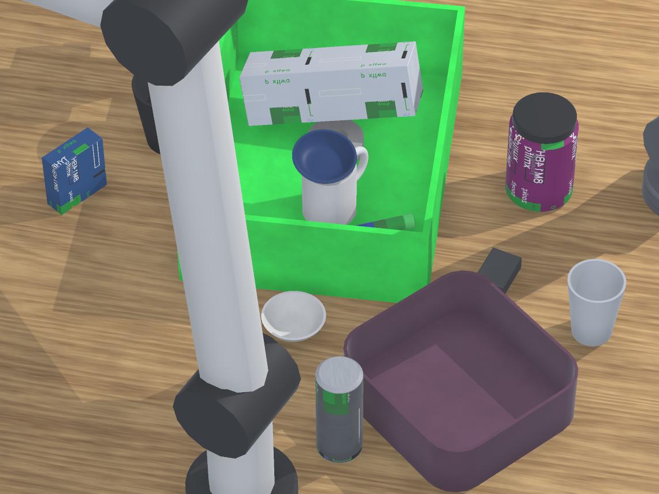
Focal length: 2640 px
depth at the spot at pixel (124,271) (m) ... 3.2
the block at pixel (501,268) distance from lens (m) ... 3.17
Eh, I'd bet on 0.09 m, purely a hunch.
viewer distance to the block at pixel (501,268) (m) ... 3.17
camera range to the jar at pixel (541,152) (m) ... 3.17
